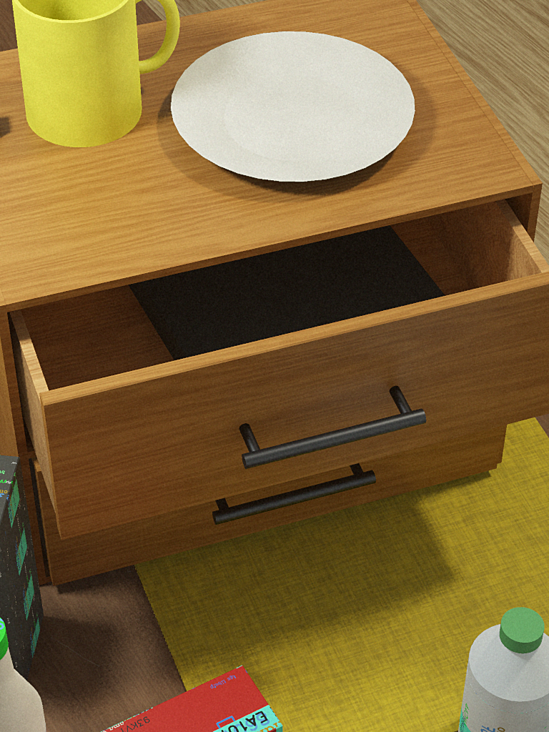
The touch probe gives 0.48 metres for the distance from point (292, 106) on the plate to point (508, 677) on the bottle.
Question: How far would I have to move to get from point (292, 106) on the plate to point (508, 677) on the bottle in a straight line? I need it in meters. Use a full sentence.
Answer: The direct distance between point (292, 106) on the plate and point (508, 677) on the bottle works out to 0.48 metres.

